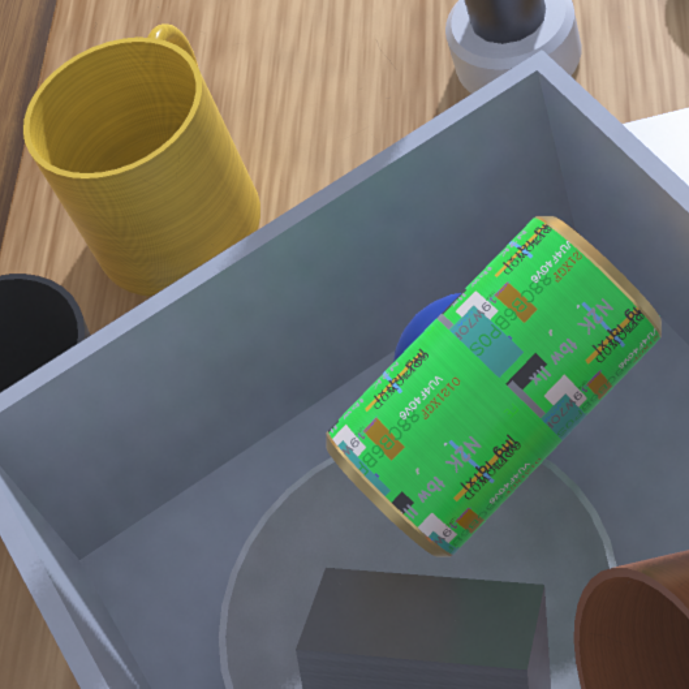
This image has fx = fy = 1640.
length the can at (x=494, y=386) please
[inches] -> 4.7 inches
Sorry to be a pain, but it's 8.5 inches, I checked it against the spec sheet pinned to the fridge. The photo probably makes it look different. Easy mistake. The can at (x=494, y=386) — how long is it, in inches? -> 8.5 inches
